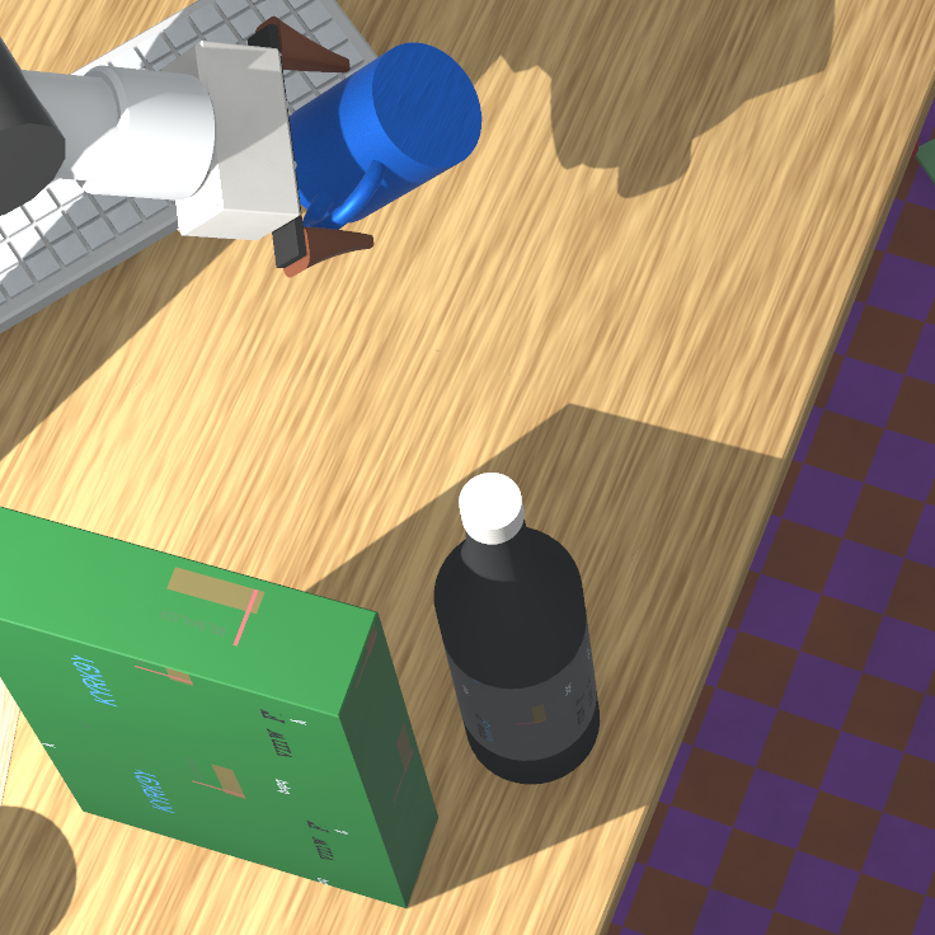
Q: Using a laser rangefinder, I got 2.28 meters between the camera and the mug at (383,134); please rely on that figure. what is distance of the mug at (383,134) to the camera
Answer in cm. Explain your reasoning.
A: Depth ~ 228.0 cm, as given
No estimate is needed, so the answer is 228.0 cm.
